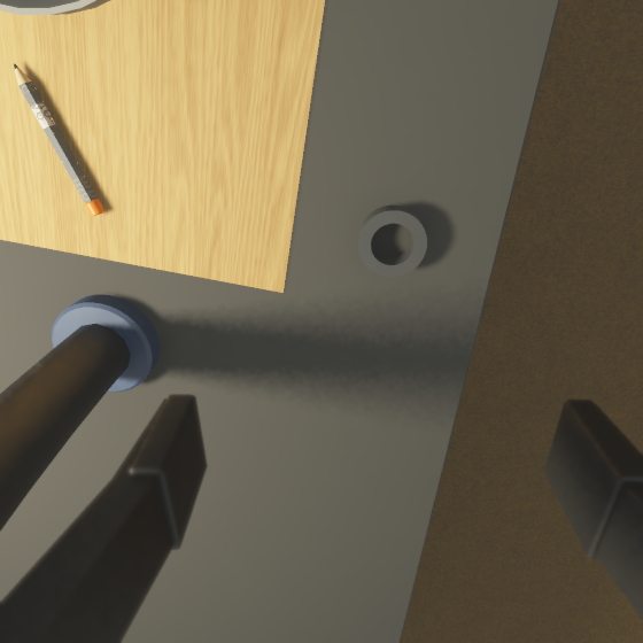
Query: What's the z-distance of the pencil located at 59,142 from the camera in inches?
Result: Approximately 13.5 inches.
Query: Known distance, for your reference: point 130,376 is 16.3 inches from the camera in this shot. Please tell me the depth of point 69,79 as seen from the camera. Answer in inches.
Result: Approximately 13.1 inches.
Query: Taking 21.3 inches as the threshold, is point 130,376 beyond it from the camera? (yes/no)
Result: No.
